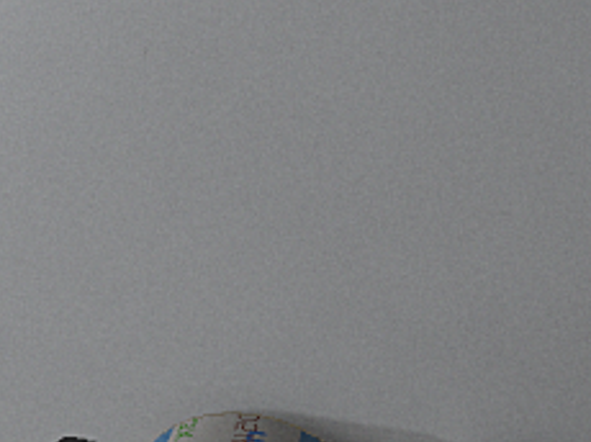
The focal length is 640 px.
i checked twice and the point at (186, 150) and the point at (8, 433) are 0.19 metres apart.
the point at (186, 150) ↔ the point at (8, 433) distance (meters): 0.19
